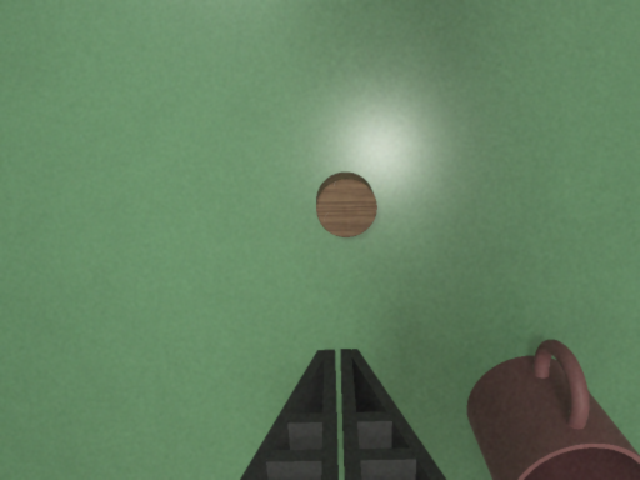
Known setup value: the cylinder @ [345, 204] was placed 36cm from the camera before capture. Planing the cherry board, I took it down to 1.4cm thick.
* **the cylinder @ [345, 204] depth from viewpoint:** 36cm
